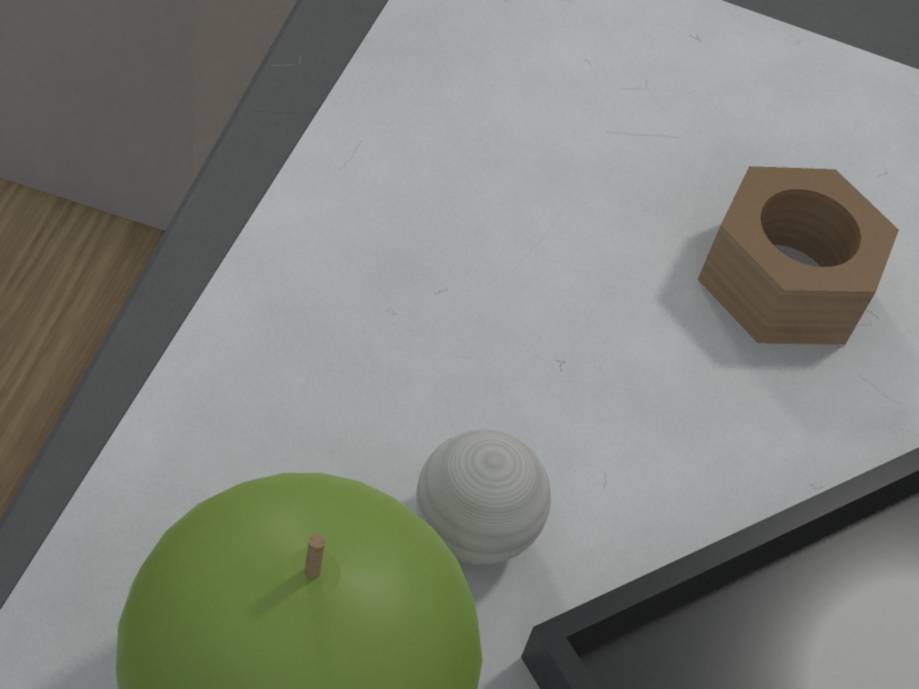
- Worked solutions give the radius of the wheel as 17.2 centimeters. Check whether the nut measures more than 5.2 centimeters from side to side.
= No
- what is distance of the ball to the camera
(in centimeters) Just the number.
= 29.2
